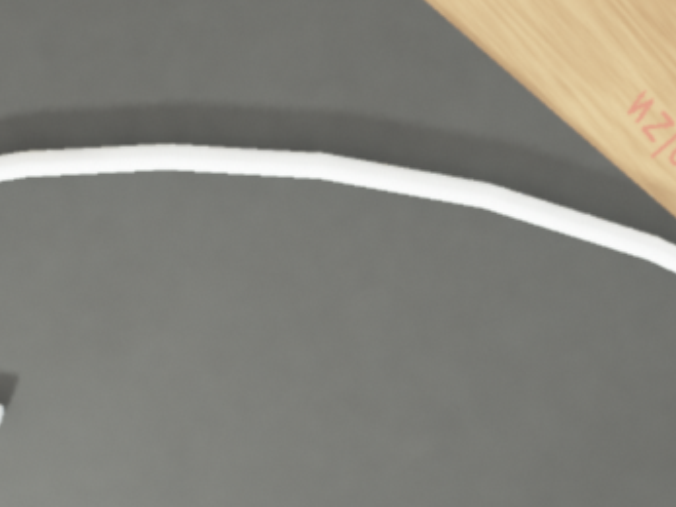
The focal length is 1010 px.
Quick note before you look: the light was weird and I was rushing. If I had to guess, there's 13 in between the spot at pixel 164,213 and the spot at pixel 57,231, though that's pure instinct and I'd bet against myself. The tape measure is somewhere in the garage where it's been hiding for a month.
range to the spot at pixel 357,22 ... 9 in
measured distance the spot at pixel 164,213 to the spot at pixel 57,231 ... 1 in
